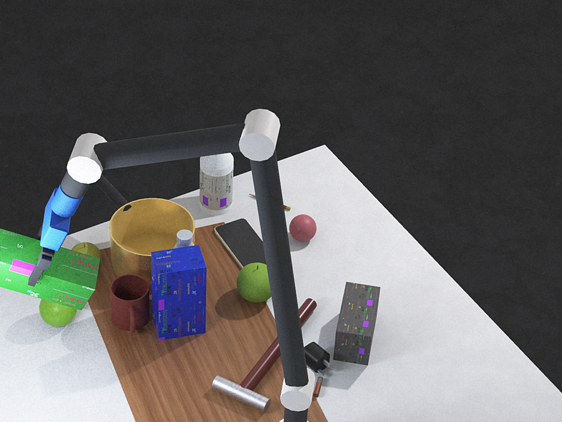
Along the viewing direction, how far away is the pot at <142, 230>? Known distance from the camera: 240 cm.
240 cm

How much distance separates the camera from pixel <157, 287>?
217 cm

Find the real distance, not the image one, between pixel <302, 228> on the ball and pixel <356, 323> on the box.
25 cm

